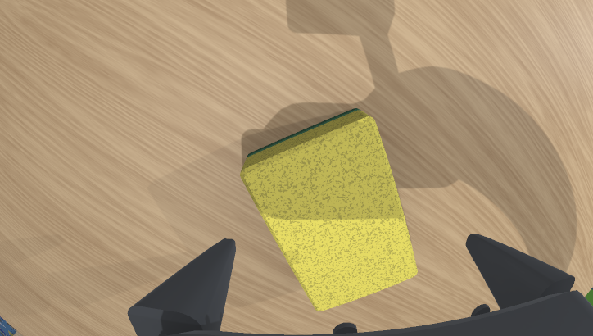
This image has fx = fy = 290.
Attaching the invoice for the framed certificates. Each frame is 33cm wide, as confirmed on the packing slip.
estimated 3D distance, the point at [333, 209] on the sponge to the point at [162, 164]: 10.1cm
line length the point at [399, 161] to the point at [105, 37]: 18.8cm
